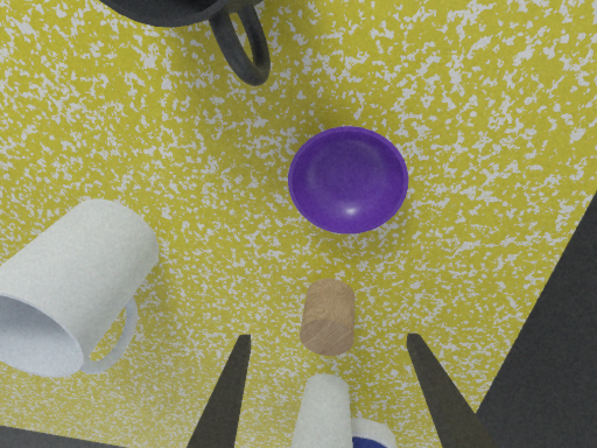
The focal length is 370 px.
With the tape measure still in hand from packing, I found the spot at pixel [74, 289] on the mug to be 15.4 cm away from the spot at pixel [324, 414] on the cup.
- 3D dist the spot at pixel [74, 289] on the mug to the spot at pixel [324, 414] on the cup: 15.4 cm
